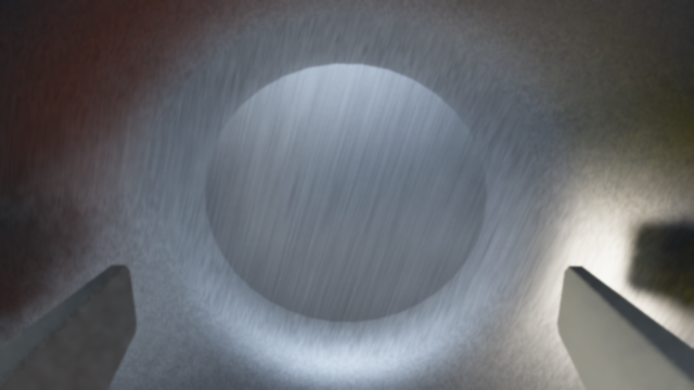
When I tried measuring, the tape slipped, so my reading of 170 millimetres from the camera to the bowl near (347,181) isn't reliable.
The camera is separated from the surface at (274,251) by 166 millimetres.
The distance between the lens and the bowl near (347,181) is 158 millimetres.
